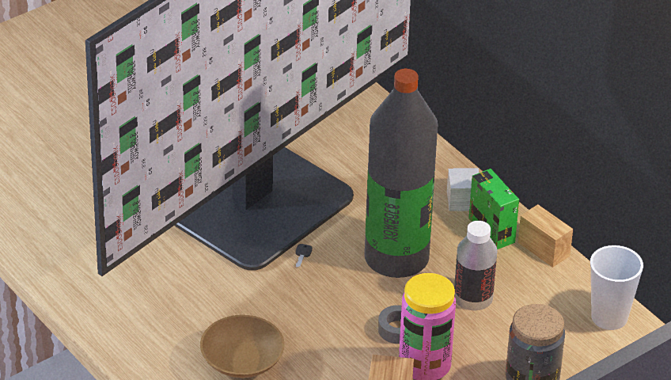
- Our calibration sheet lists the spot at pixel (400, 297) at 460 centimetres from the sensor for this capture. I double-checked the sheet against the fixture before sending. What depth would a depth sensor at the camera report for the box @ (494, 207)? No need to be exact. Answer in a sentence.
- The depth is 465 centimetres.
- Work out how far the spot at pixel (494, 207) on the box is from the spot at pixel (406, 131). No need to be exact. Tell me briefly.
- Straight line: 31 centimetres.
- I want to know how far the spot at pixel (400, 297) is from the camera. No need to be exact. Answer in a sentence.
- It's 460 centimetres.
